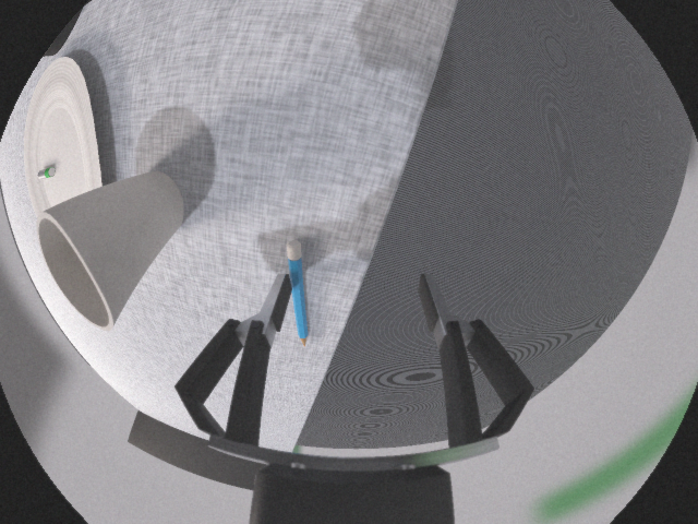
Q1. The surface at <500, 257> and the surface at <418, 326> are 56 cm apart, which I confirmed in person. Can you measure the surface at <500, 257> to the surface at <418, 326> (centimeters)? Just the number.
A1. 56

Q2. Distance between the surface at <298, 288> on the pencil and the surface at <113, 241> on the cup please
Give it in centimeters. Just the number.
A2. 11.5

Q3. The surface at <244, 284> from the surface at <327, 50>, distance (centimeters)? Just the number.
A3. 15.9

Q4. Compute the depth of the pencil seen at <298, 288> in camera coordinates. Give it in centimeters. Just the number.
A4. 15.1

